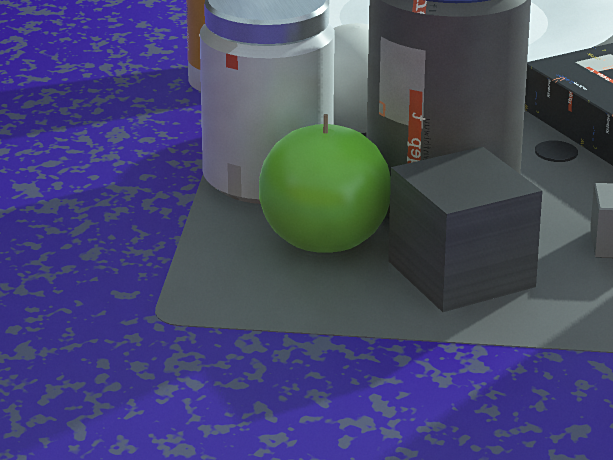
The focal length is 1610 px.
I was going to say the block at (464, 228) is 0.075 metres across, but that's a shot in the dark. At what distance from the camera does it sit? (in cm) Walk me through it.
Physical size ~ 7.7 cm
Opposite edges: (389, 227), (539, 231)
Size in the image = sqrt((539 - 389)**2 + (231 - 227)**2) = 150 px
Distance = focal length * physical size / size in the image = 1610 * 7.7 / 150 = 82.6 cm
